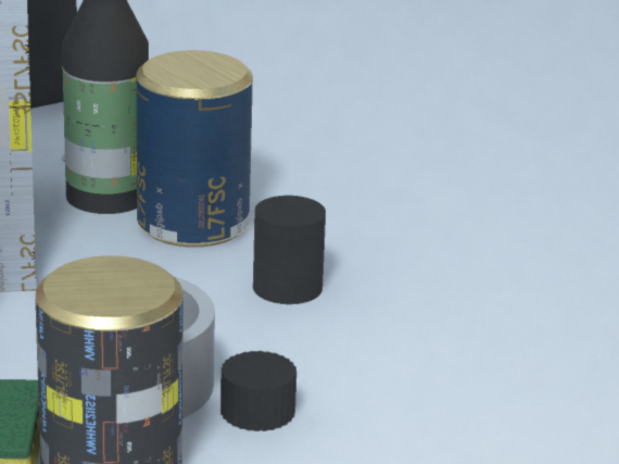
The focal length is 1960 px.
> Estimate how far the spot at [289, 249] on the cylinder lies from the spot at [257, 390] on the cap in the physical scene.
Roughly 14.7 centimetres
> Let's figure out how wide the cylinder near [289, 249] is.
Roughly 4.2 centimetres
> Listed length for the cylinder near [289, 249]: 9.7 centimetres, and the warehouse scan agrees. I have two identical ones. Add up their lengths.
19.4 centimetres
